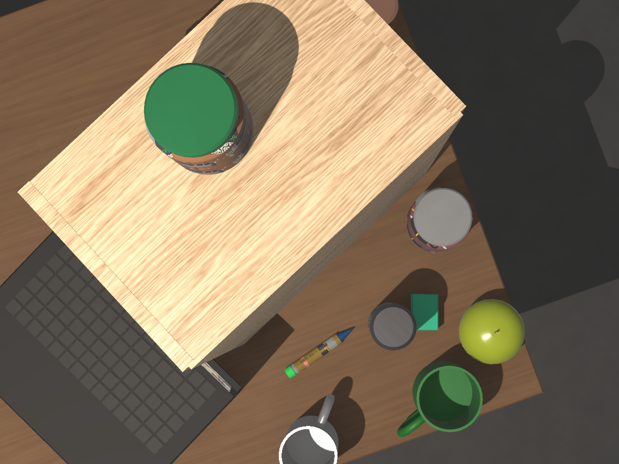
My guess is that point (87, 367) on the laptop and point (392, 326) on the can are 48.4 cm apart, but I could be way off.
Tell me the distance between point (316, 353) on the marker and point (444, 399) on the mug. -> 16.7 cm
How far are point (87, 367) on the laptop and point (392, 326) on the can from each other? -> 39.8 cm
